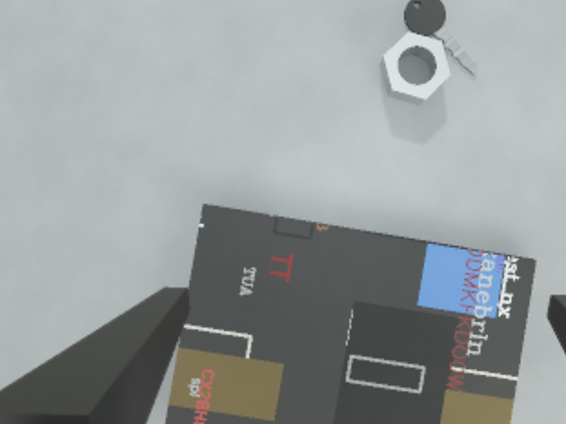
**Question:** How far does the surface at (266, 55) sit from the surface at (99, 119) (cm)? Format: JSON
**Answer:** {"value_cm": 9.8}

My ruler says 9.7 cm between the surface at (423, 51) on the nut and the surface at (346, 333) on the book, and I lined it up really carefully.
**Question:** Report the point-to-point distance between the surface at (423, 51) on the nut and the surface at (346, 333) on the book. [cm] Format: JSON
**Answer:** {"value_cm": 9.7}

